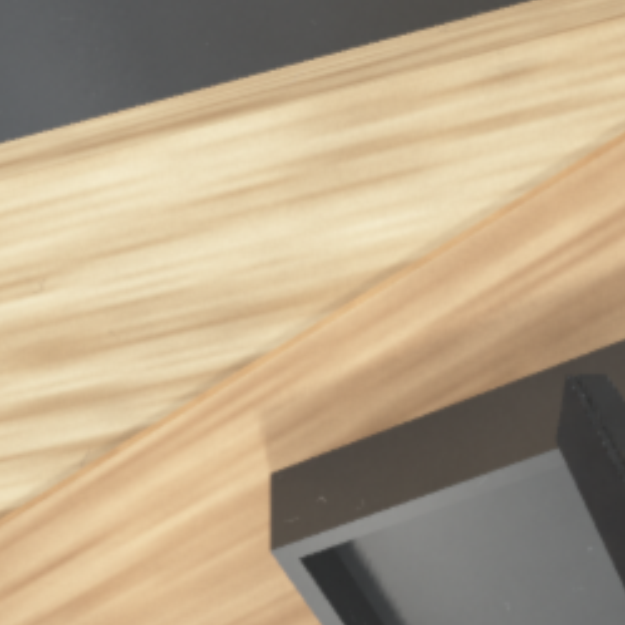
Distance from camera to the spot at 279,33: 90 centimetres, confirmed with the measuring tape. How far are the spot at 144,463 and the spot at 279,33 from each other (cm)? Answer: roughly 79 centimetres
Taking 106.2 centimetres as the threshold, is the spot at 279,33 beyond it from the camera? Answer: no
